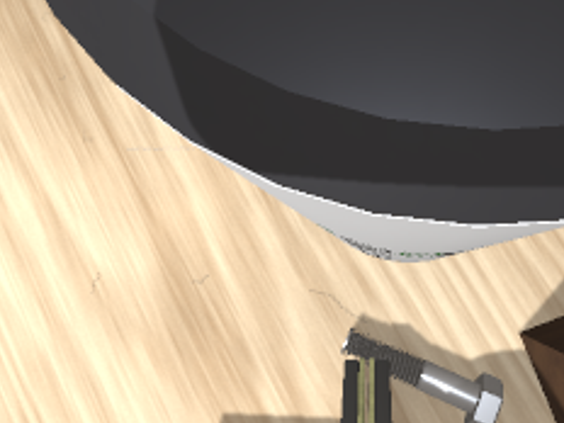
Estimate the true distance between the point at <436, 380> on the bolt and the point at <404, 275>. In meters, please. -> 0.029
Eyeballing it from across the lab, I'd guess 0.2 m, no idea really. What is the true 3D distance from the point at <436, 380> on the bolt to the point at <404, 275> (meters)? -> 0.029
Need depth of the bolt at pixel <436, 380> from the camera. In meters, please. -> 0.124
